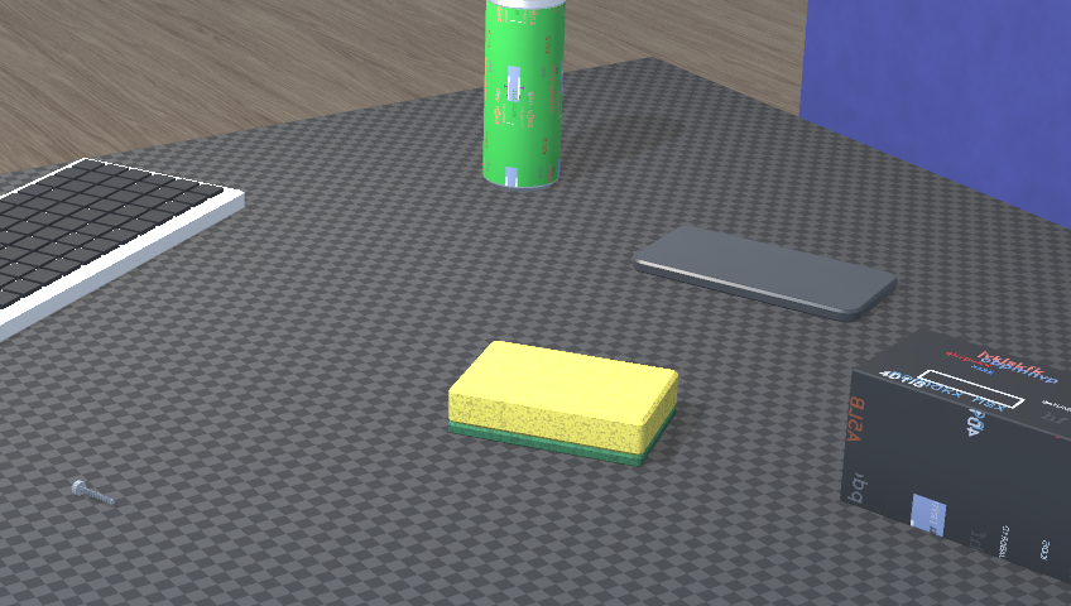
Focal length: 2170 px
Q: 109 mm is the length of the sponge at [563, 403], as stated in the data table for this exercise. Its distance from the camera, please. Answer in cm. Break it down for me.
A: Actual size = 10.9 cm (your figure)
Edge pixels: (454, 384), (671, 421)
Apparent size = √((671 − 454)² + (421 − 384)²) = 220 px
Distance = focal length × actual size / apparent size = 2170 × 10.9 / 220 = 107.5 cm
